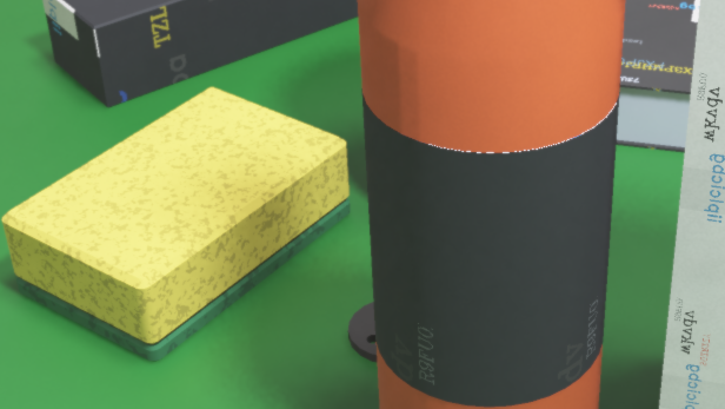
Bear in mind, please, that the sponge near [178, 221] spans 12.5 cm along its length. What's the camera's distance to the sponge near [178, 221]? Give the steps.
Actual span = 12.5 cm (your figure)
Endpoints: (48, 307), (329, 134)
Apparent span = sqrt((329 - 48)^2 + (307 - 134)^2) = 330 px
Focal length ≈ 1430 px
Depth = focal length * actual span / apparent span = 1430 * 12.5 / 330 = 54.2 cm
